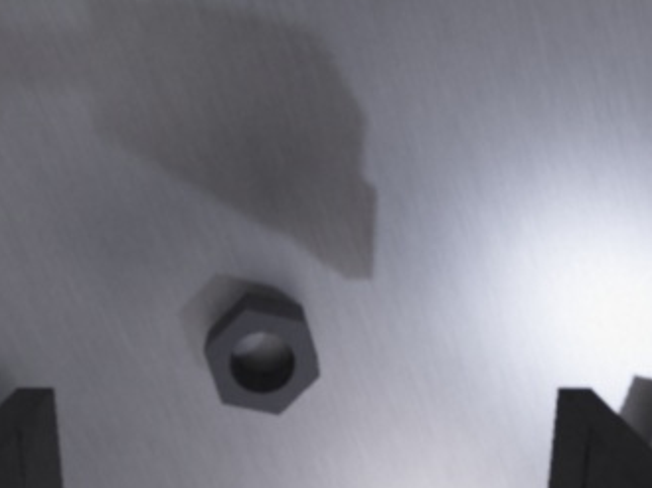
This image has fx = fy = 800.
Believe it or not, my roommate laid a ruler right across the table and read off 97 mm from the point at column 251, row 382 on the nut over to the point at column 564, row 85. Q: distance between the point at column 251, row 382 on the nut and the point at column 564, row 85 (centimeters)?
9.7 cm

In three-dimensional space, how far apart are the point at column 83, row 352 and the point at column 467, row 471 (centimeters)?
9.9 cm

